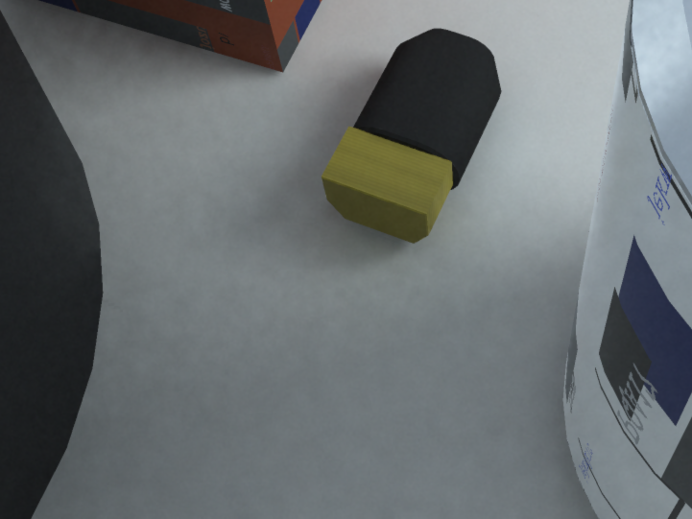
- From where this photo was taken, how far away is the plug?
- I'd say 202 millimeters.
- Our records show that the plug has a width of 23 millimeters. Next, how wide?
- I'll go with the given 23 millimeters.
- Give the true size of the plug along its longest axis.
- 44 millimeters.
